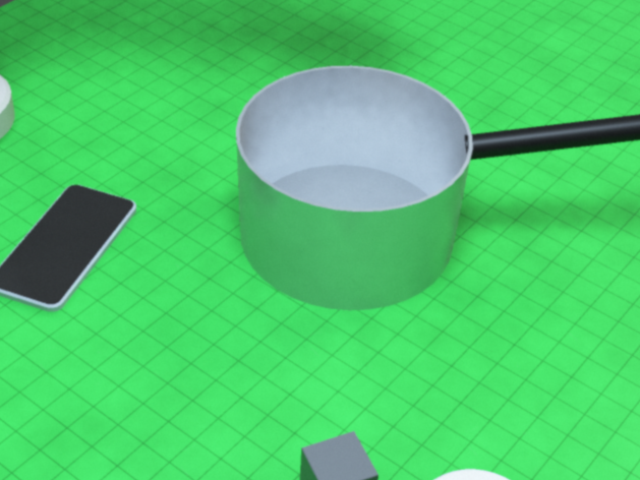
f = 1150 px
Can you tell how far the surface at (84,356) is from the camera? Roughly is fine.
Approximately 93 centimeters.

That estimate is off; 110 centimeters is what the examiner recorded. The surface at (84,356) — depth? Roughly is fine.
110 centimeters.

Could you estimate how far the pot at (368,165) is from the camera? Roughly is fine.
Approximately 132 centimeters.

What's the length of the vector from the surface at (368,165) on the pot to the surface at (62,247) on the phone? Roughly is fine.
Approximately 36 centimeters.

